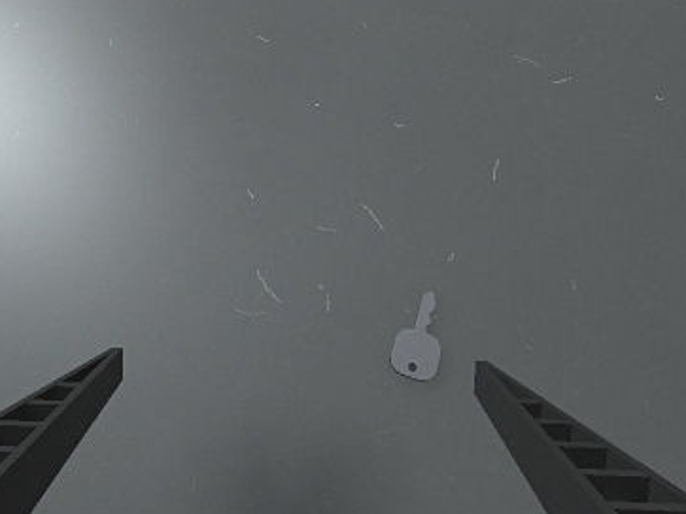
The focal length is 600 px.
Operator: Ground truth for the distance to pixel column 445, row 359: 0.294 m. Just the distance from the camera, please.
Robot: 0.294 m
